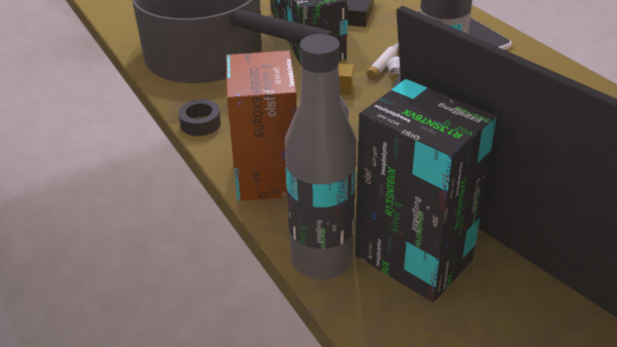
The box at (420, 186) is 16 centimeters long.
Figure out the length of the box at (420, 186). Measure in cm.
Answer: 16 centimeters
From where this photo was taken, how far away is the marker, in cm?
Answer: approx. 85 centimeters
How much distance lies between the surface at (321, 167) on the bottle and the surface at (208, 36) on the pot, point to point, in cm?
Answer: approx. 33 centimeters
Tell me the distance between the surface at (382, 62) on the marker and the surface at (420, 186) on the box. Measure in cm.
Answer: approx. 35 centimeters
